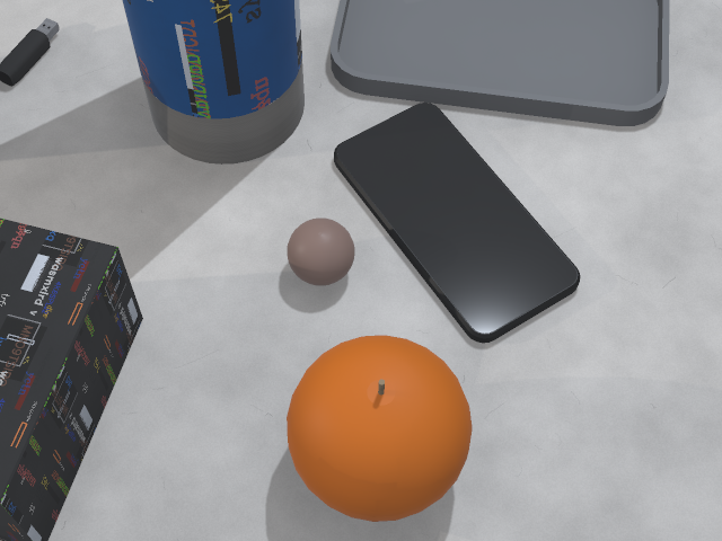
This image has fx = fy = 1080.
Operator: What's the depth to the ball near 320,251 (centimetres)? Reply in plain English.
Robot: Depth: 53.3 cm.
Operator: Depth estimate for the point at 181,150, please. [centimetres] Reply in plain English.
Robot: Around 59.8 cm.
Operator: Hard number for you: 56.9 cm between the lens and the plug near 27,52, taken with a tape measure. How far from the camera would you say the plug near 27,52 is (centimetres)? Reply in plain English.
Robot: That's 56.9 cm.
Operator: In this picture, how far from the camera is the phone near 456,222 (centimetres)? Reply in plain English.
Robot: Depth: 52.2 cm.
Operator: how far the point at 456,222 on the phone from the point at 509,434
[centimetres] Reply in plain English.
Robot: It comes to 10.8 cm.
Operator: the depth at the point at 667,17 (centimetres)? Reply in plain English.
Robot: Depth: 58.4 cm.
